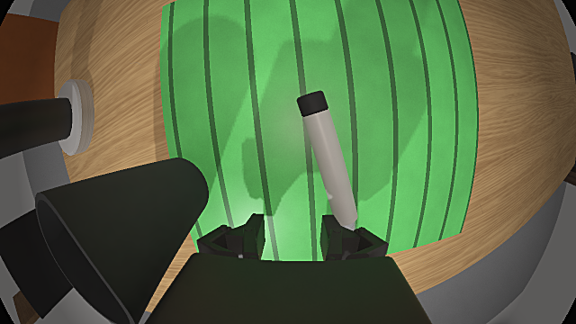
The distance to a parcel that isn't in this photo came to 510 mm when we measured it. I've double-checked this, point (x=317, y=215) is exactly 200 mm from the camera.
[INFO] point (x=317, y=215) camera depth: 200 mm
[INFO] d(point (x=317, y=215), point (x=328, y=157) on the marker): 72 mm
